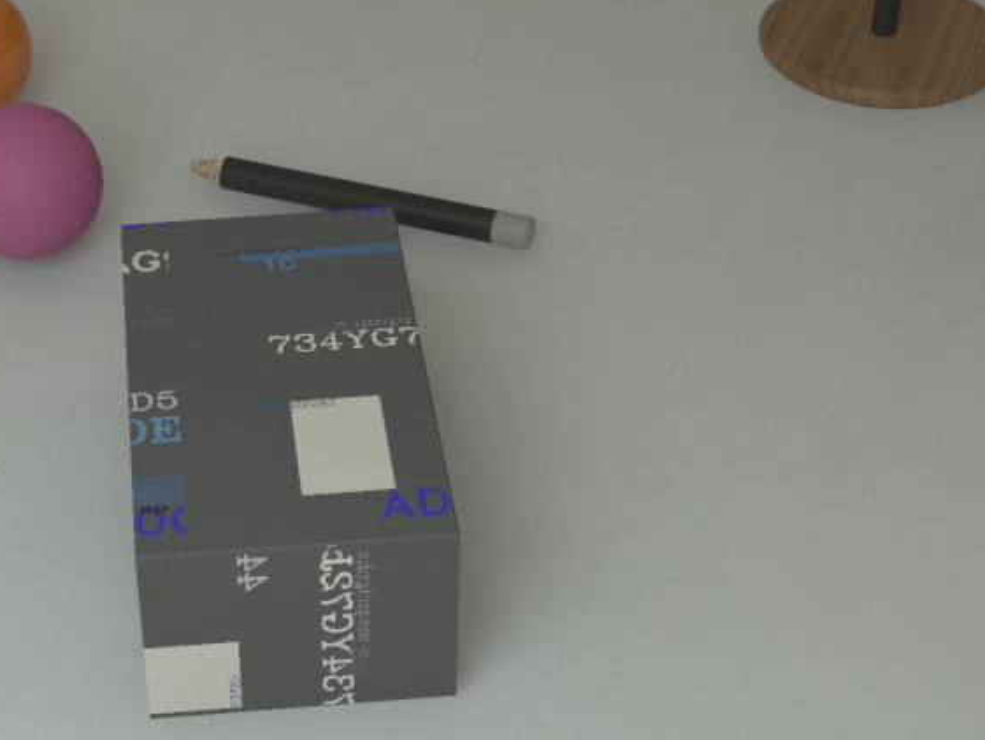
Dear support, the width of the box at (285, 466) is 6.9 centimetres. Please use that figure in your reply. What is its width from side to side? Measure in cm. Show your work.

Physical size = 6.9 cm (your figure)
There's nothing to calculate: the width is 6.9 cm.
